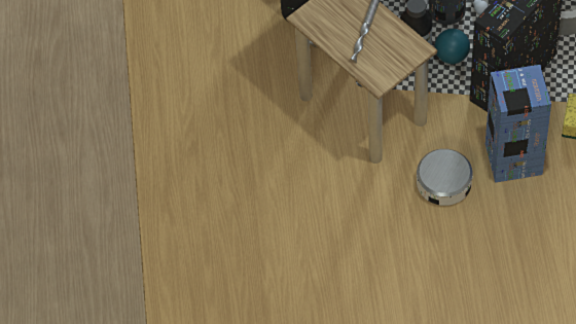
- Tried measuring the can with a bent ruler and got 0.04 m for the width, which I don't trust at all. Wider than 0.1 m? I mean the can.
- nope
